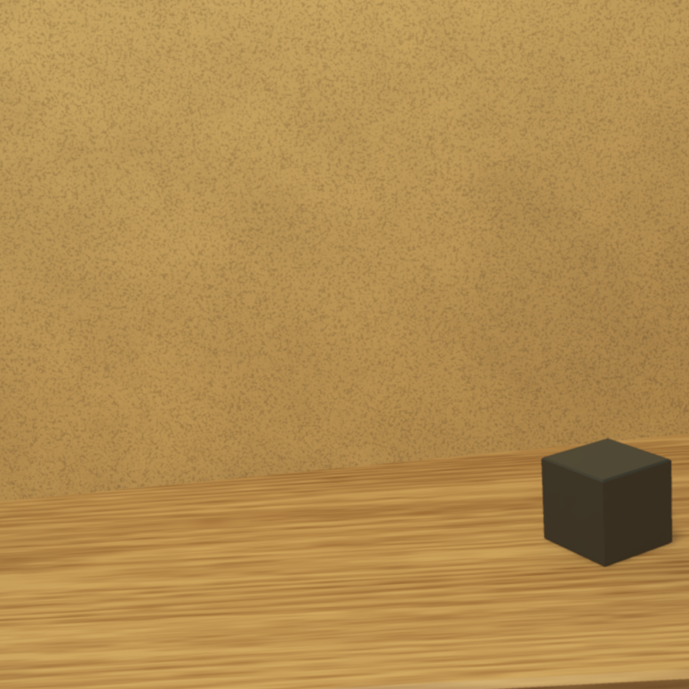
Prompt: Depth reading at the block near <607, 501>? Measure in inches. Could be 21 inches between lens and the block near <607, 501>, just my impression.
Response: Roughly 16.5 inches from the viewpoint.

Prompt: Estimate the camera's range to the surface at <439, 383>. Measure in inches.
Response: Close to 21.3 inches.

